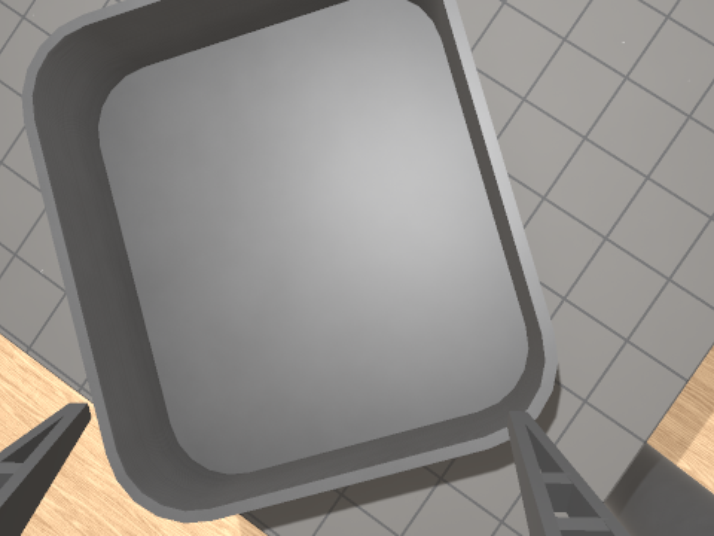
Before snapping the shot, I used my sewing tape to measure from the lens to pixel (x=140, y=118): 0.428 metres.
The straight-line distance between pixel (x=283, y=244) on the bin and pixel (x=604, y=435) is 0.249 metres.
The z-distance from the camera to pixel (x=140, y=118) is 0.428 metres.
